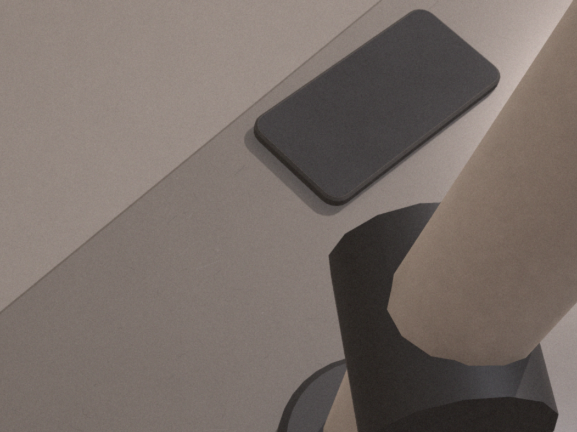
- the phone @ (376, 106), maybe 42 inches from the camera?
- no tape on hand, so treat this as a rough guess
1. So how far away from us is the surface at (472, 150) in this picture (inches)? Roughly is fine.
28 inches
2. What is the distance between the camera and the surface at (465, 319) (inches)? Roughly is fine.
17 inches
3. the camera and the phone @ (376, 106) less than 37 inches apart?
Yes
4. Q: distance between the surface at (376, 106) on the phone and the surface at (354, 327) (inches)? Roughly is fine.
11 inches
